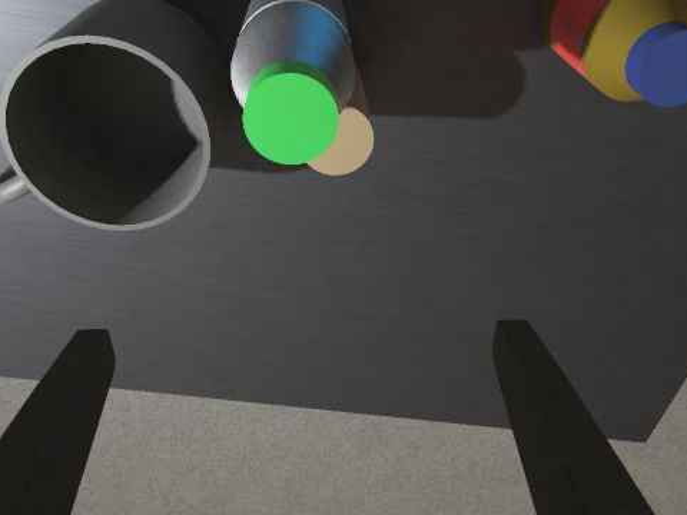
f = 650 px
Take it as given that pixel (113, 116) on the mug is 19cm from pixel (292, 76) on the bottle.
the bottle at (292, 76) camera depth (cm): 20
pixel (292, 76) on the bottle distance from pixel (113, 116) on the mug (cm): 19
